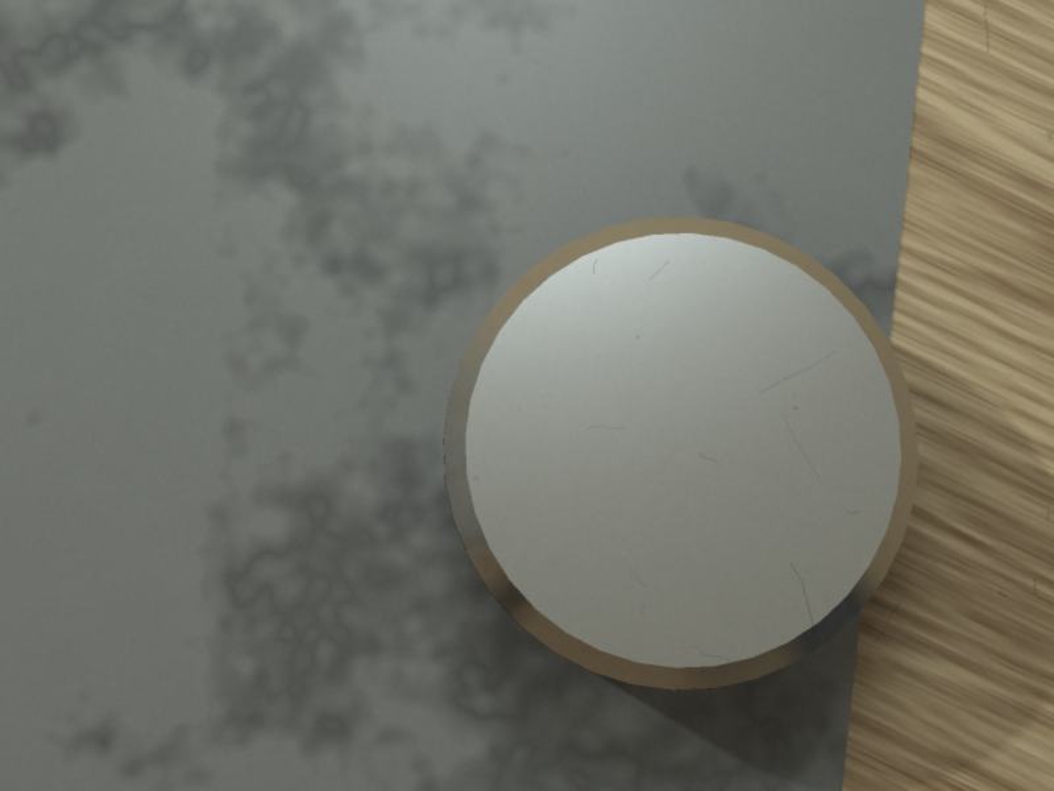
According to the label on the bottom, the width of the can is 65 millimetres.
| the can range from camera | 221 millimetres |
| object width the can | 65 millimetres |
